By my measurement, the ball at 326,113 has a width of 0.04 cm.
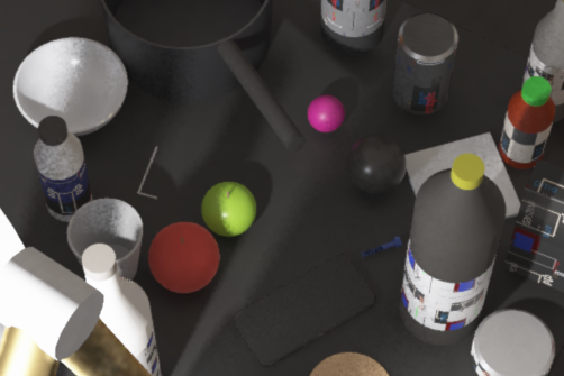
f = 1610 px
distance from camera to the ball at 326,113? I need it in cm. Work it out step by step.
0.04 cm can't be right, so I'll go by the picture.
Physical size ≈ 4.1 cm
Opposite edges: (308, 113), (344, 113)
Size in pixels = 344 - 308 = 36 px
Distance = focal length · physical size / size in pixels = 1610 · 4.1 / 36 = 183.4 cm
